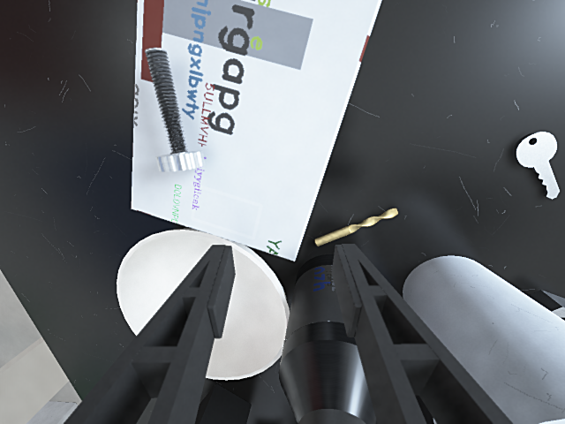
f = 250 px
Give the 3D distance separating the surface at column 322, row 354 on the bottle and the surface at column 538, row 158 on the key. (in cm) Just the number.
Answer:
16
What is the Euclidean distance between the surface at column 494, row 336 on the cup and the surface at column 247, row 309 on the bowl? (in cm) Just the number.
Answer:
16.3
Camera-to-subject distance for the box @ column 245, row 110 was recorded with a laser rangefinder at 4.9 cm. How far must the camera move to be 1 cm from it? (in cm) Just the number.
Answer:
3.9
